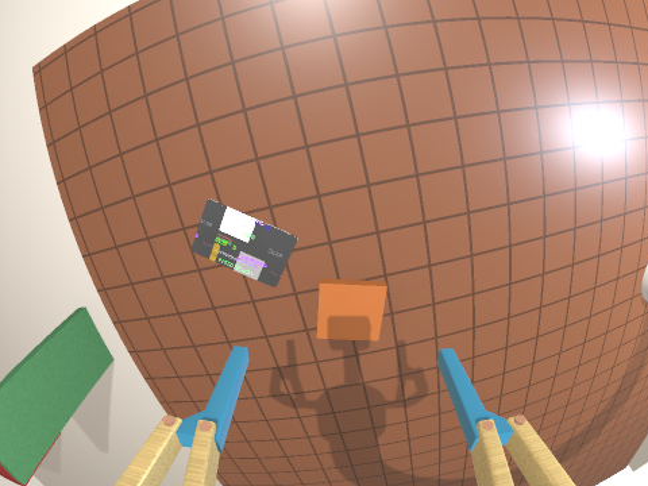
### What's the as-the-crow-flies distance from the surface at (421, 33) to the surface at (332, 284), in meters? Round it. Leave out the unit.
0.23

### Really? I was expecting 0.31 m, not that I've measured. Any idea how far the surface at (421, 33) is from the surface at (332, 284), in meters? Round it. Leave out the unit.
0.23

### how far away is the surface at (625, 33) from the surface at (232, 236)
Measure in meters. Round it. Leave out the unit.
0.47

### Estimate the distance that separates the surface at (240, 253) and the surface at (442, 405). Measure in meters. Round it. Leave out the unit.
0.3

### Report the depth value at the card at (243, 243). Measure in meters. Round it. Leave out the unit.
0.29

